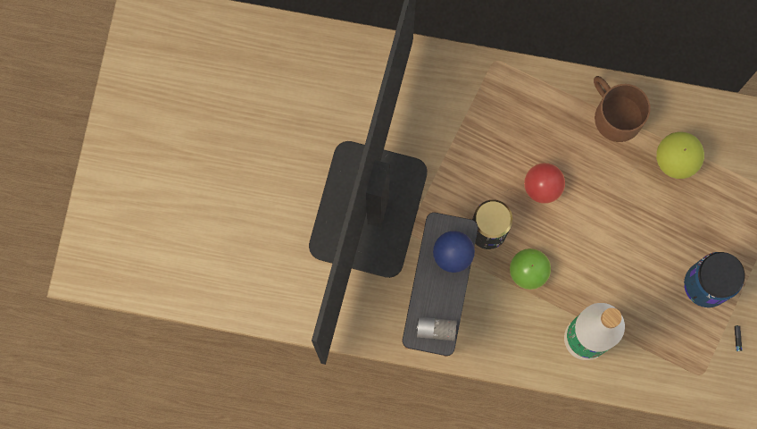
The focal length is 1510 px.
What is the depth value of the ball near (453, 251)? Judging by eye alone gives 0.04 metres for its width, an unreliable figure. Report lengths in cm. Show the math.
Actual size: about 6.5 cm
Edge pixels: (439, 237), (468, 266)
Size in pixels = sqrt((468 - 439)^2 + (266 - 237)^2) = 41 px
Distance from the camera = focal length * actual size / size in pixels = 1510 * 6.5 / 41 = 239.4 cm
